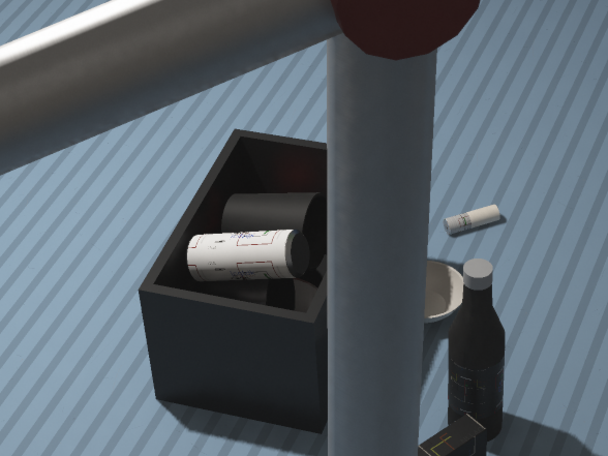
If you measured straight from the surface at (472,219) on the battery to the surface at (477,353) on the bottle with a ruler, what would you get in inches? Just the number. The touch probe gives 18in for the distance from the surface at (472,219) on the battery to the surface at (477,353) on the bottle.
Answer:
18
